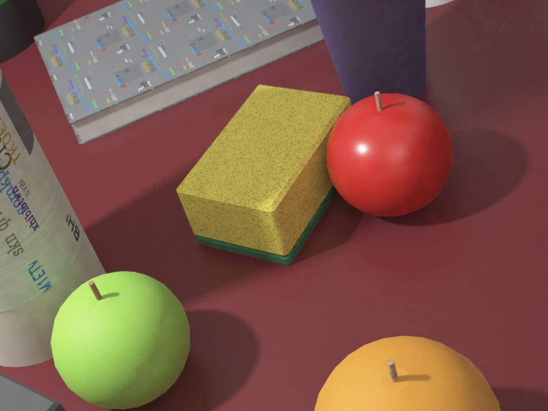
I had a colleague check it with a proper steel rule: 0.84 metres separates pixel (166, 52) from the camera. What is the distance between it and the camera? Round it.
0.84 metres.
